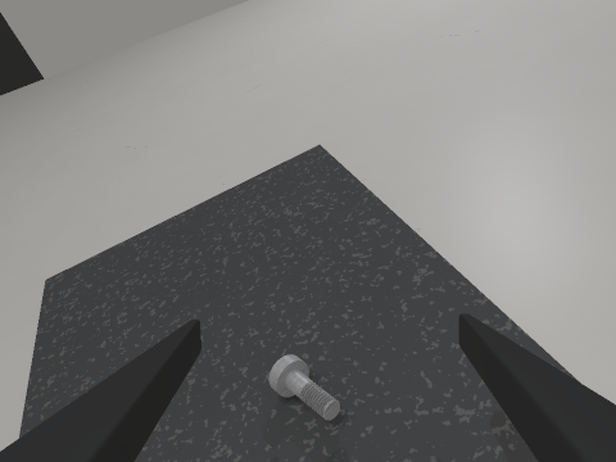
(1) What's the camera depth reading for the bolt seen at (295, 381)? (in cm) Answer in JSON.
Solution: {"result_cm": 19.2}
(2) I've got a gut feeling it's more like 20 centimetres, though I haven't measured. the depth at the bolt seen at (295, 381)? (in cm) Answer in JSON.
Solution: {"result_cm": 19.2}
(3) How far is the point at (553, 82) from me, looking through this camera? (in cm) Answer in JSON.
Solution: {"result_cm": 32.7}
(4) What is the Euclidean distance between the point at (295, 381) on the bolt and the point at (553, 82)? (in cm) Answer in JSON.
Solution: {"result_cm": 25.7}
